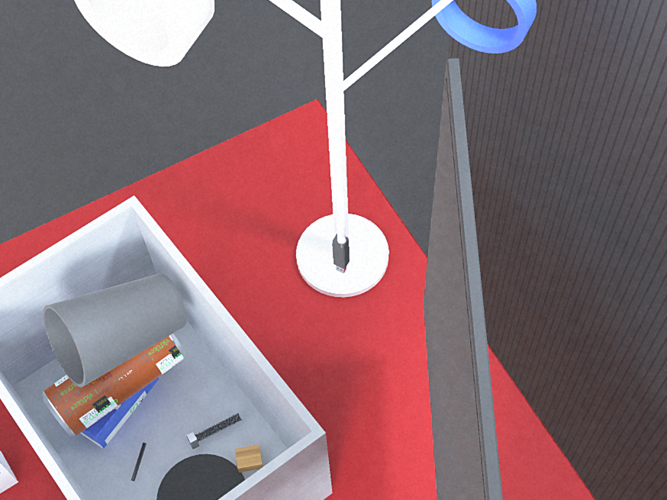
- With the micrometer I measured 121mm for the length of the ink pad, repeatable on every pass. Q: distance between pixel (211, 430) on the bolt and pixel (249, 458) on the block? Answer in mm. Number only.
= 50
